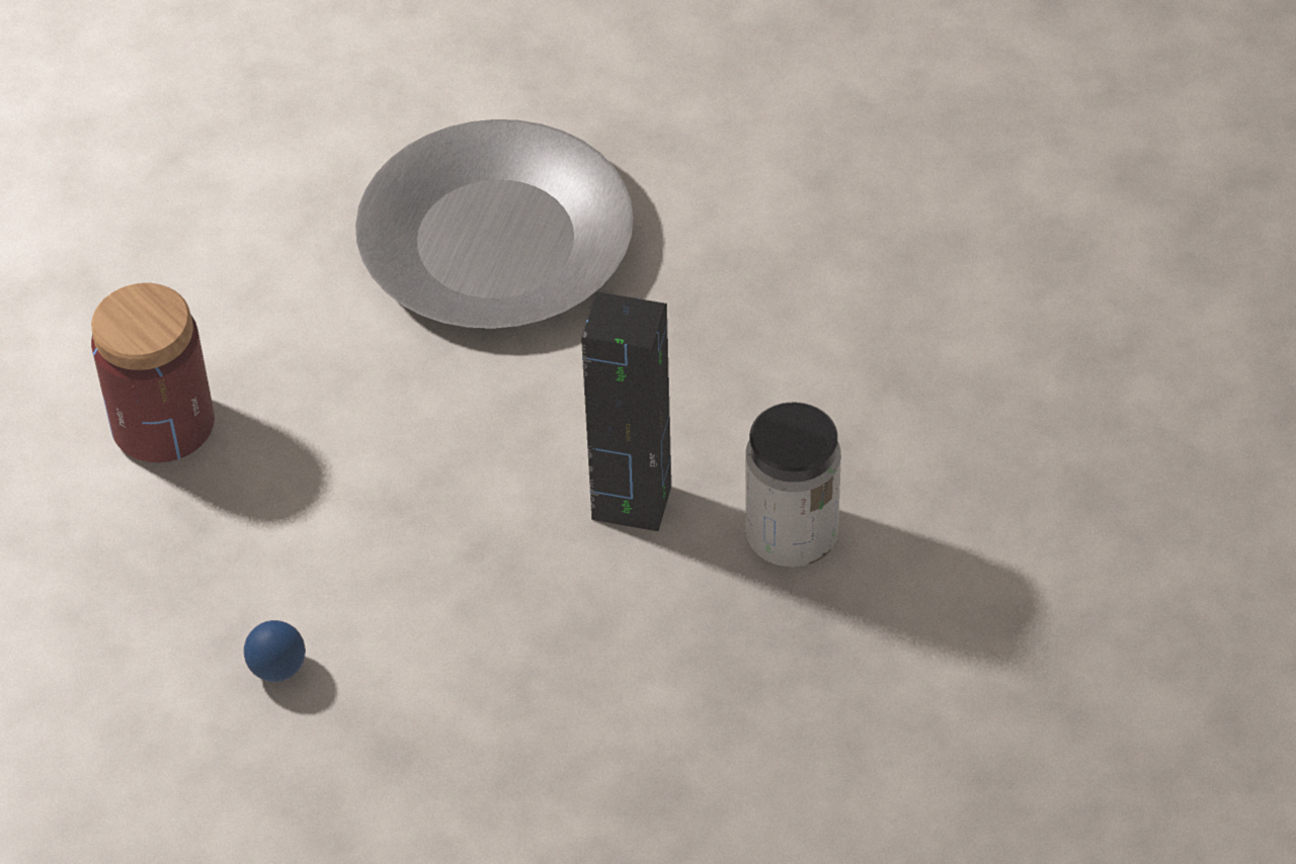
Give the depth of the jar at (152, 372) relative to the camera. Somewhere near 2.23 meters.
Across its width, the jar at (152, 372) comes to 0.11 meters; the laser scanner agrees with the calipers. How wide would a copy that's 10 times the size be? Going by the figure you gave, it's 1.1 meters.
